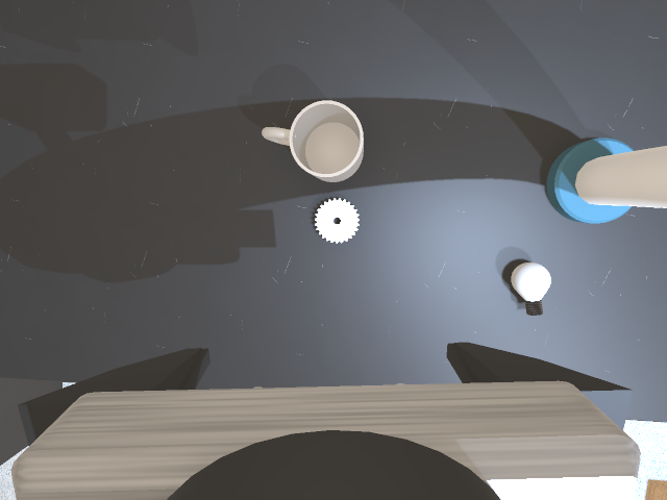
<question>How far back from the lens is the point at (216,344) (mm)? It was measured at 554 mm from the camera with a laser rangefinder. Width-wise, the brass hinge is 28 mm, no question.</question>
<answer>554 mm</answer>
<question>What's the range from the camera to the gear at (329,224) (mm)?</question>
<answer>500 mm</answer>
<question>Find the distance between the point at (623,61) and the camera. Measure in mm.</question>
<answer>457 mm</answer>
